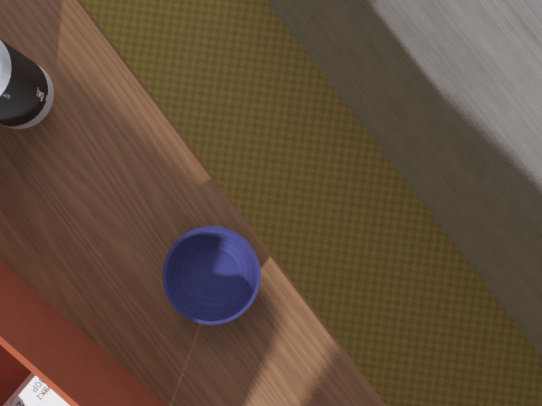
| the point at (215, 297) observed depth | 0.544 metres |
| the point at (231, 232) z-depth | 0.519 metres |
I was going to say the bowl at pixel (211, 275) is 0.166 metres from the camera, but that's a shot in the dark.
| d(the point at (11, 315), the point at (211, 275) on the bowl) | 0.166 metres |
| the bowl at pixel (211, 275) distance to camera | 0.545 metres |
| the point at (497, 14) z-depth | 0.549 metres |
